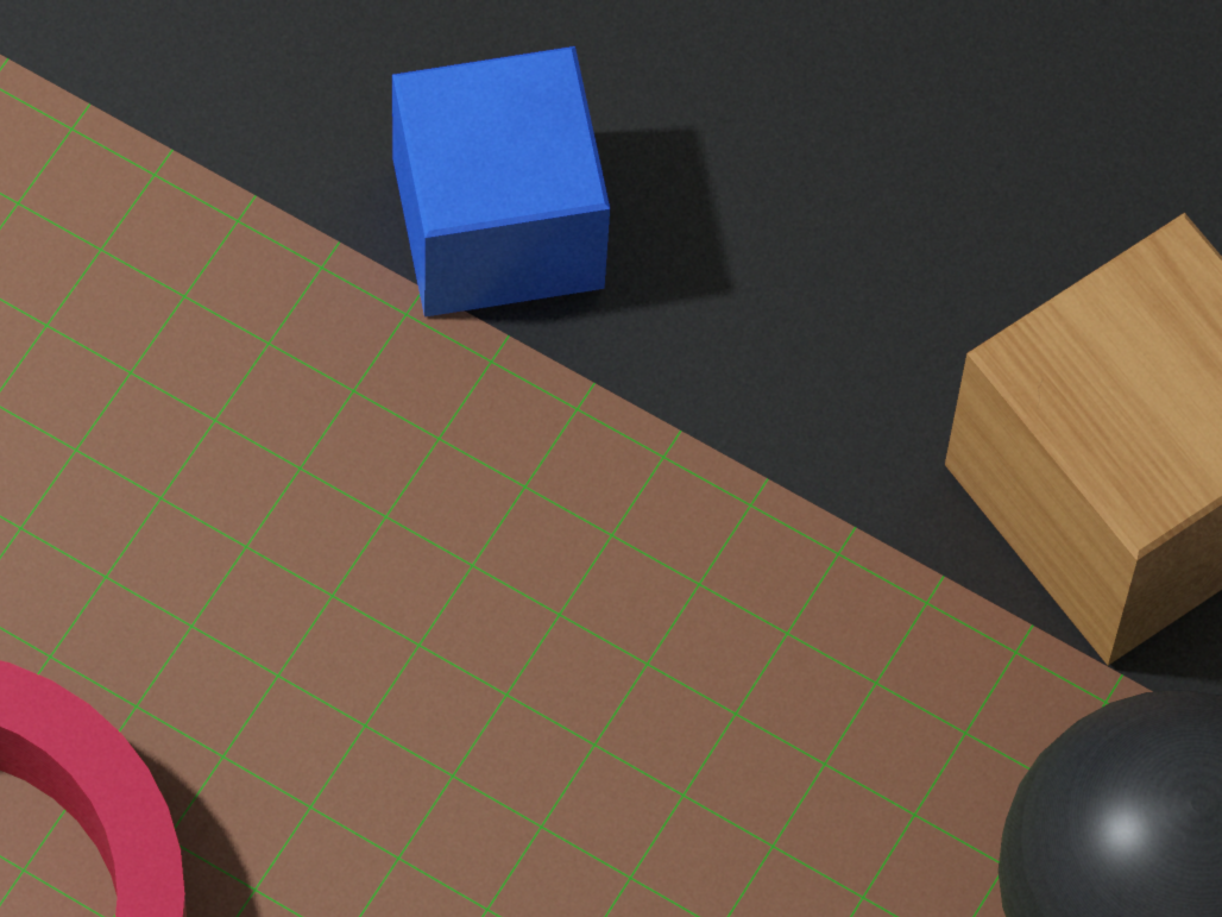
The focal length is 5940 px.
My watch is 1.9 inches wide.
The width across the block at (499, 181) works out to 1.6 inches.
